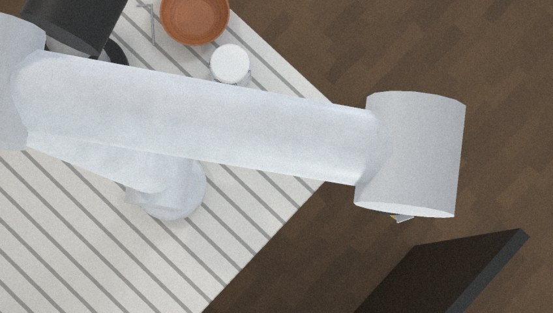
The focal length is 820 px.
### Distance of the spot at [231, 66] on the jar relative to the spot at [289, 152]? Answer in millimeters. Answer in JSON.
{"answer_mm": 660}

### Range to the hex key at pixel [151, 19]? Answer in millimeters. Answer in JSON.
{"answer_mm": 1489}

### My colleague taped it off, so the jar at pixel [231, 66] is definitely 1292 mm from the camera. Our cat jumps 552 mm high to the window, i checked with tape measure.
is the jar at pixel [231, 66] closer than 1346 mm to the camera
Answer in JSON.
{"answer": true}

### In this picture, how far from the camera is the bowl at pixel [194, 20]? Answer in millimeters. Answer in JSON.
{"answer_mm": 1406}

